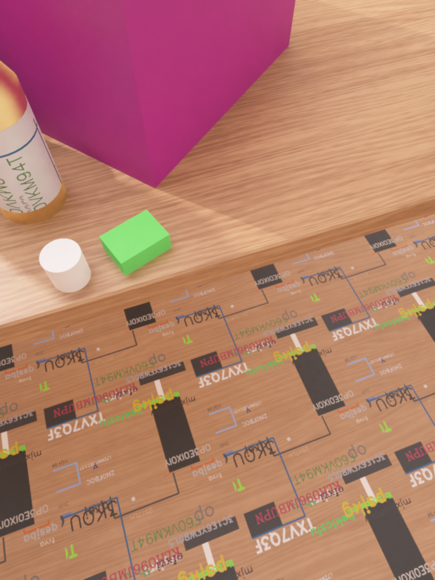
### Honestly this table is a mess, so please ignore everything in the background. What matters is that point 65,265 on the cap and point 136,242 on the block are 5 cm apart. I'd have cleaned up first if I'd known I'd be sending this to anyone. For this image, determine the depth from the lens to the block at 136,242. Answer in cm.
~29.7 cm.

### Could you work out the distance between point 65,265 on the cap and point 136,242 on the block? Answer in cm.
5 cm.

